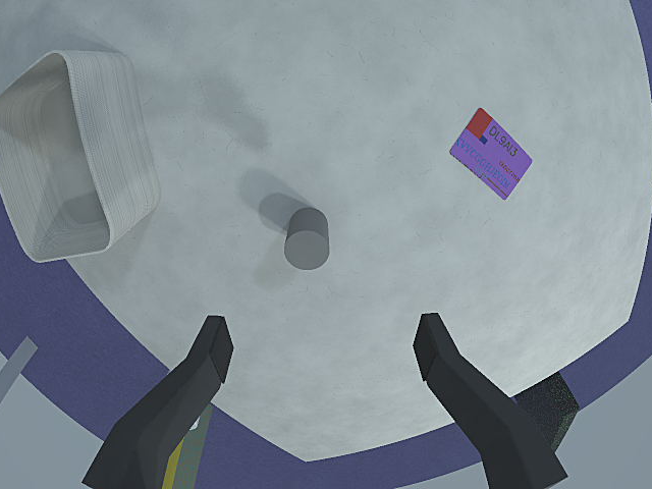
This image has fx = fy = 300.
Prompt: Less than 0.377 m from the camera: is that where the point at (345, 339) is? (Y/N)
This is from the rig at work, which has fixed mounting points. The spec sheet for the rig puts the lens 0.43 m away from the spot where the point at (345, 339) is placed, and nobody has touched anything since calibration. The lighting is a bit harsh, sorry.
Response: N

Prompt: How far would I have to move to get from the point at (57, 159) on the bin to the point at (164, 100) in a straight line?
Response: roughly 0.197 m

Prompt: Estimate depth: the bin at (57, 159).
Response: roughly 0.274 m

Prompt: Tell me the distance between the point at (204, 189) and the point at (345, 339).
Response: roughly 0.291 m

